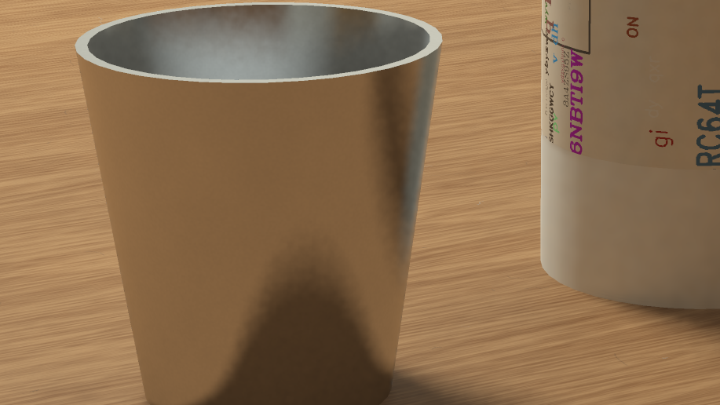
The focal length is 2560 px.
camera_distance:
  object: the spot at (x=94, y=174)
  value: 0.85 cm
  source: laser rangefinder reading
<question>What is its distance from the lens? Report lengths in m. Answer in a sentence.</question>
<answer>About 0.848 m, going by the photo. Is 0.85 cm a typo?</answer>
